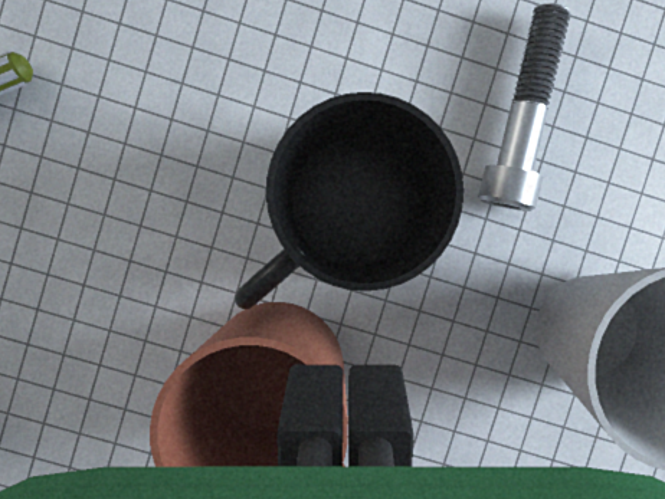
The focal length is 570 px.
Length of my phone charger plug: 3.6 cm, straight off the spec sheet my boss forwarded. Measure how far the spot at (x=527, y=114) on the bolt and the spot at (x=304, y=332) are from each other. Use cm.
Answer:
In the real scene, the spot at (x=527, y=114) on the bolt and the spot at (x=304, y=332) are separated by 16.1cm, point to point.
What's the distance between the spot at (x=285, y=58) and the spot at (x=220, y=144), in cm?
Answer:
The spot at (x=285, y=58) and the spot at (x=220, y=144) are 5.9cm apart.
